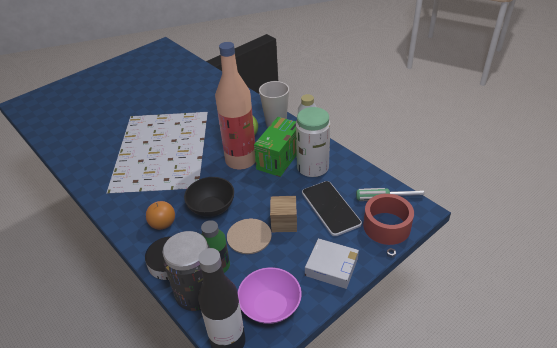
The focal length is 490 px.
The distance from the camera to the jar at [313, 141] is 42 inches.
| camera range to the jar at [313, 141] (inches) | 42 |
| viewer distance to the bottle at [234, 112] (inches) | 42 |
